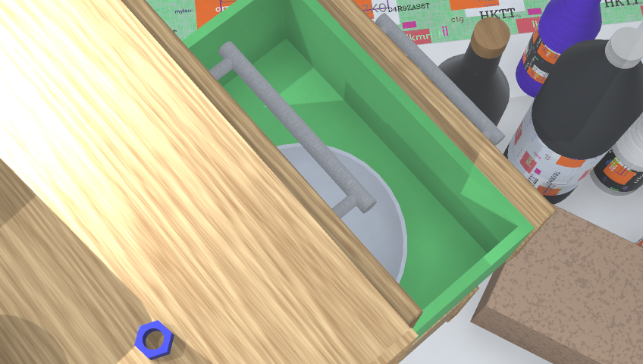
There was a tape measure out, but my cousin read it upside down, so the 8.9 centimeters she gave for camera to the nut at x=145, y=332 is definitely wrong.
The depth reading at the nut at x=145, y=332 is 43.4 centimeters.
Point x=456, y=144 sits 64.2 centimeters from the camera.
